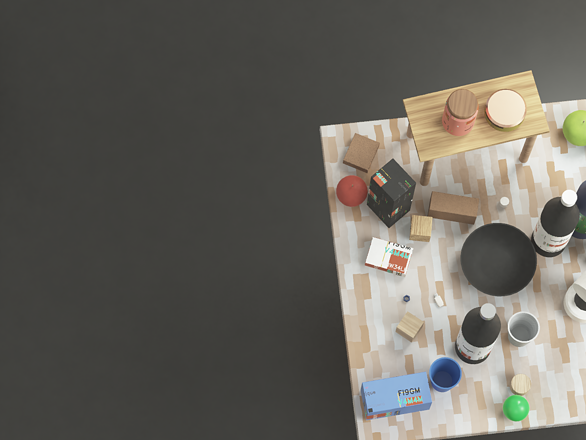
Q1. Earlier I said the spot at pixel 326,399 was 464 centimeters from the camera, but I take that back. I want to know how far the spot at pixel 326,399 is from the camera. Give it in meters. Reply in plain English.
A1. 4.59m, roughly.

